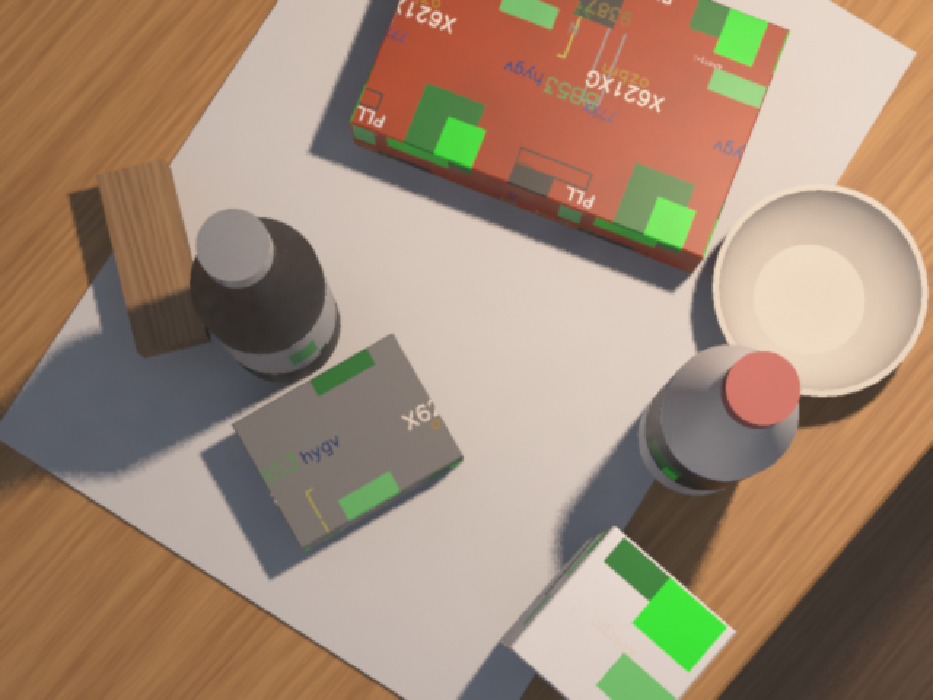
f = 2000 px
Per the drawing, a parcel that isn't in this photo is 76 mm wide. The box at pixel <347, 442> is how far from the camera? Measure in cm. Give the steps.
Real size ≈ 9.1 cm
Edge pixels: (268, 488), (427, 397)
Apparent size = sqrt((427 - 268)^2 + (488 - 397)^2) = 183 px
Depth = focal length * real size / apparent size = 2000 * 9.1 / 183 = 99.5 cm
